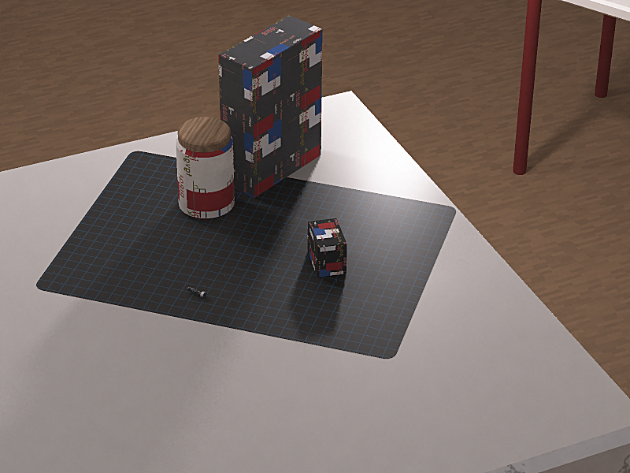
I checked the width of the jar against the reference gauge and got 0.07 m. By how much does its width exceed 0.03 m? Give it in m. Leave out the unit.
0.04

